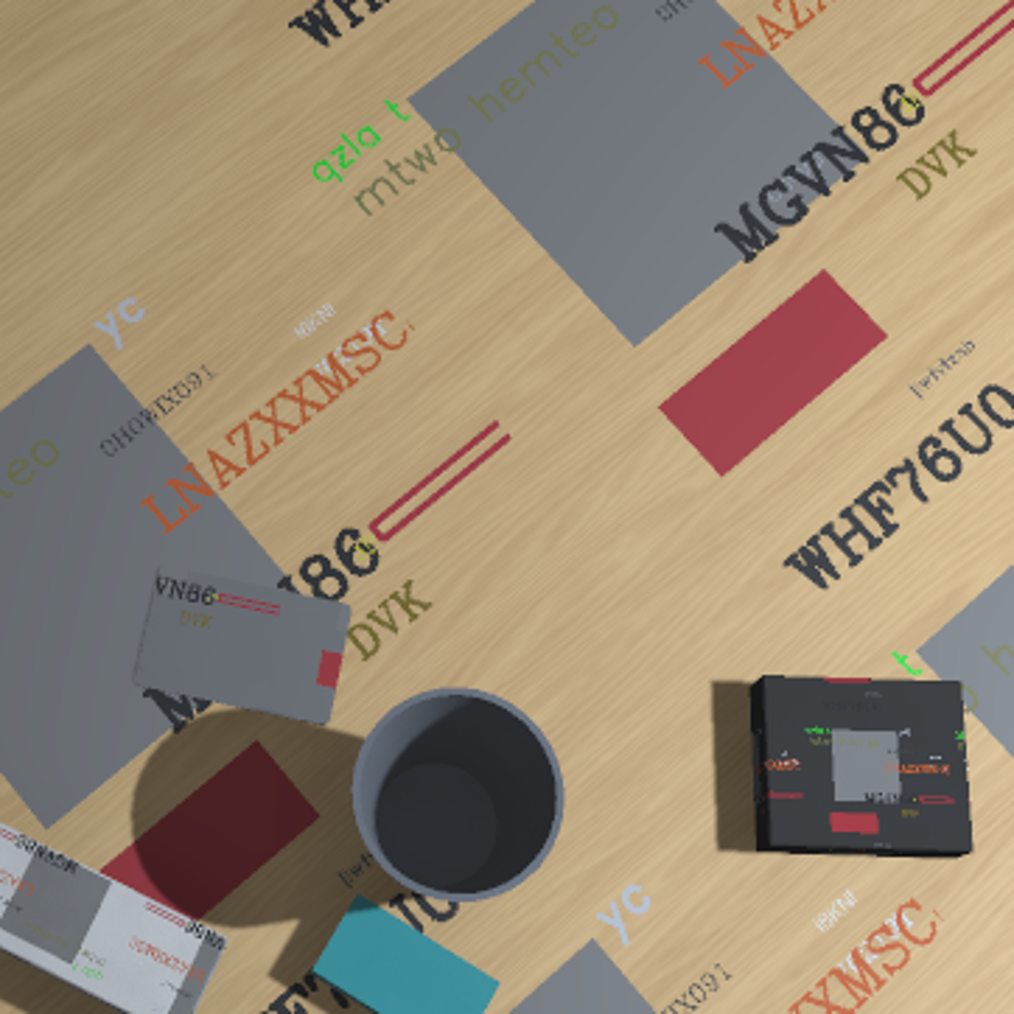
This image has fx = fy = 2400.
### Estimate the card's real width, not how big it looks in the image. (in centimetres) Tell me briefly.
Around 5.1 cm, I'd say.

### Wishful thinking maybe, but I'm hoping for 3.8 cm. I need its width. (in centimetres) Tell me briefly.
5.1 cm

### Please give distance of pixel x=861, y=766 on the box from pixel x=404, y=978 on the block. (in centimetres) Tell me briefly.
Around 21 cm.

